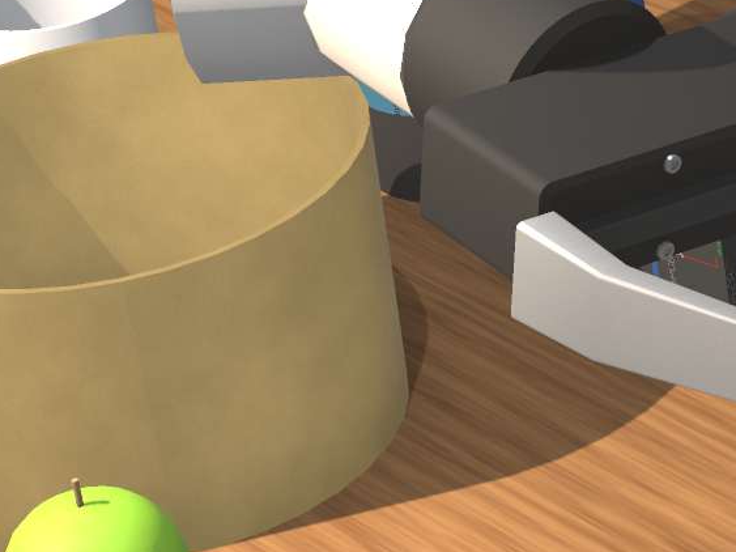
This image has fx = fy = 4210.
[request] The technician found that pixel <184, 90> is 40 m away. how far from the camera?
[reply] About 1.63 m, going by the photo. Is 40 m a typo?
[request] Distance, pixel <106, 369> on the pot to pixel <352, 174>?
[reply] About 0.11 m, straight-line.
